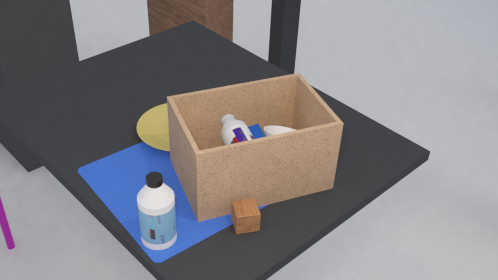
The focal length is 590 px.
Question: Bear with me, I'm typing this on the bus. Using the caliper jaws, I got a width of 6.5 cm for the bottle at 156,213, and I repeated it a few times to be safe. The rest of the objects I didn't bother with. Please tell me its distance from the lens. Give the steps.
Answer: Actual span = 6.5 cm (given)
Edge pixels: (138, 212), (175, 209)
Span in the image = sqrt((175 - 138)^2 + (212 - 209)^2) = 37 px
Depth = focal length * actual span / span in the image = 590 * 6.5 / 37 = 103.6 cm
